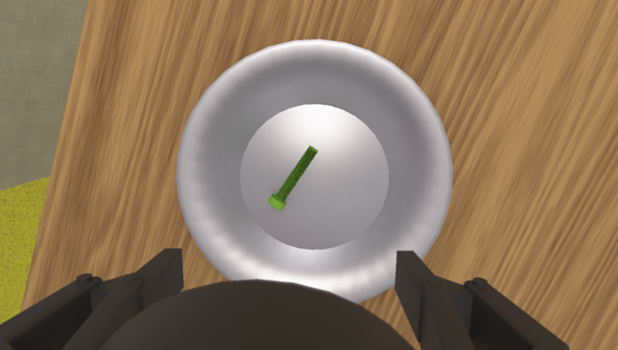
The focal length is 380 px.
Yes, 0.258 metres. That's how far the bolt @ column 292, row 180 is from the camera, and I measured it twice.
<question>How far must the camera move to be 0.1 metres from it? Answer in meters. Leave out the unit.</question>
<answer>0.158</answer>
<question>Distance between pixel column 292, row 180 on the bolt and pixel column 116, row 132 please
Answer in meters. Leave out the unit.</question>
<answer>0.128</answer>
